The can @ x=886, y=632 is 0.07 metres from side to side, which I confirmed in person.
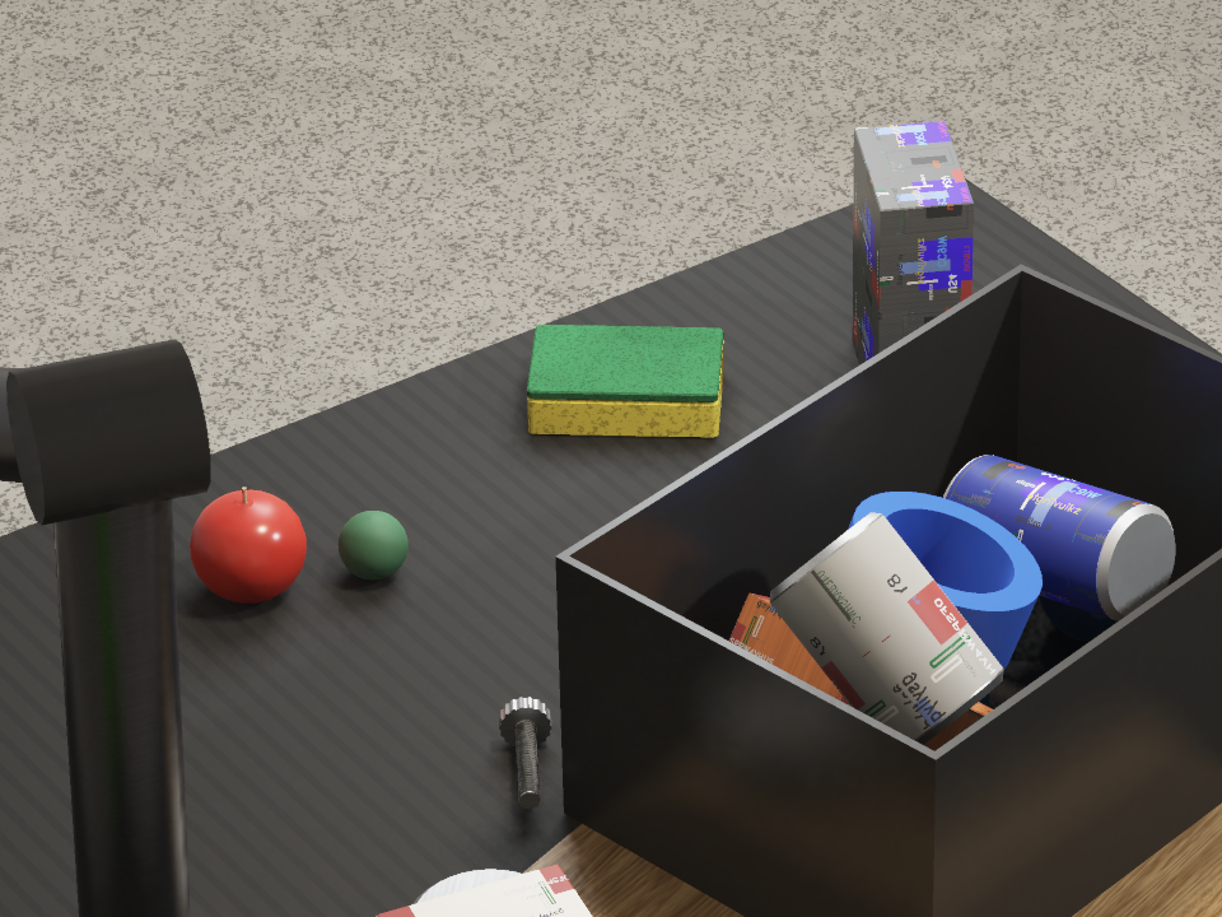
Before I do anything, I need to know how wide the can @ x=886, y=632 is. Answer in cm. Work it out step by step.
Actual span = 7.0 cm (your figure)
No estimate is needed, so the answer is 7.0 cm.
